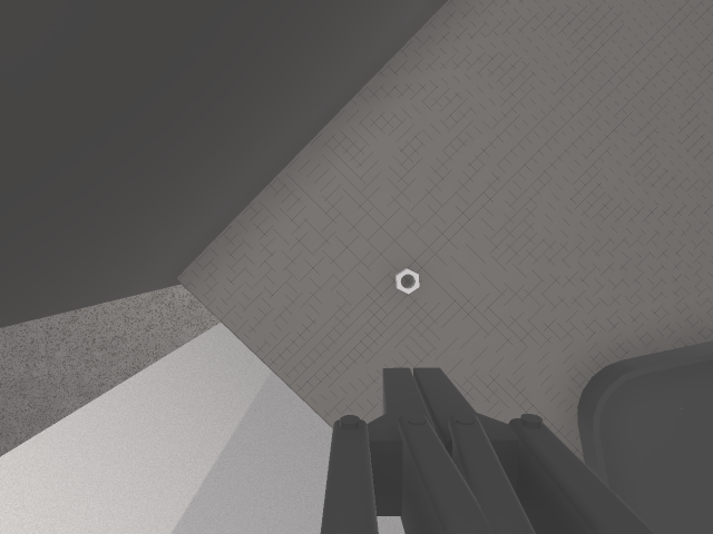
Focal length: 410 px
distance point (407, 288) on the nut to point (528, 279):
11.1cm
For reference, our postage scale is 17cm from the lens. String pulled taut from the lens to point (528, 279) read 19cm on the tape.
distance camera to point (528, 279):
19cm
